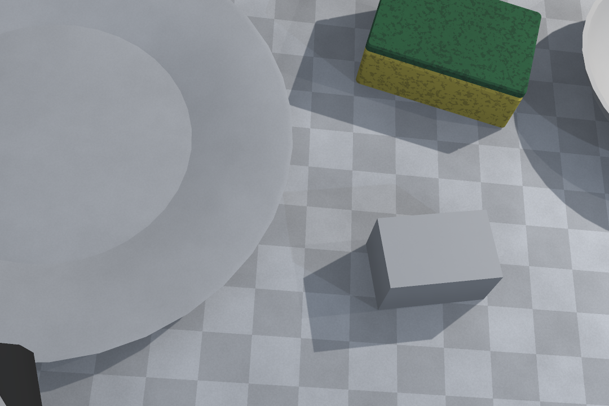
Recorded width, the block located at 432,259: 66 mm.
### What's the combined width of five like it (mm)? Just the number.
330

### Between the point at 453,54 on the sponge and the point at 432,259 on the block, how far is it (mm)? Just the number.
123

